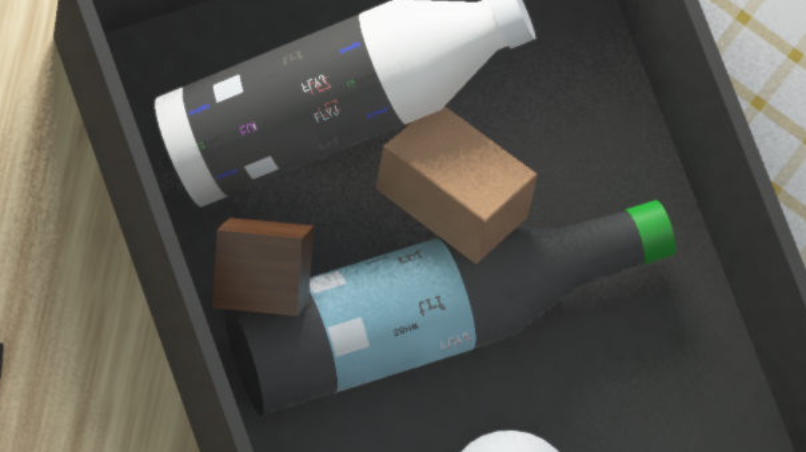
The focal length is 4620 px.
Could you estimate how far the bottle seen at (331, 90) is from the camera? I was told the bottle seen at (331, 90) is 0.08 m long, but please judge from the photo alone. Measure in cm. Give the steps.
Actual size: about 19.3 cm
Opposite edges: (171, 156), (525, 10)
Apparent size = sqrt((525 - 171)^2 + (156 - 10)^2) = 383 px
Depth = focal length * actual size / apparent size = 4620 * 19.3 / 383 = 232.8 cm
